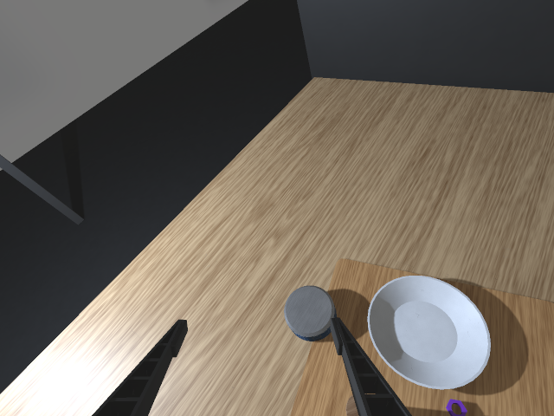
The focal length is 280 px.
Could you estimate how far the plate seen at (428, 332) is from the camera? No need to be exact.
It's roughly 42cm from the lens.

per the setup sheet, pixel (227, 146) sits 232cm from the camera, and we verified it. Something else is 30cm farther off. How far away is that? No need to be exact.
That would be 262cm.

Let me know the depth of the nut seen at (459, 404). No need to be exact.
It's 36cm away.

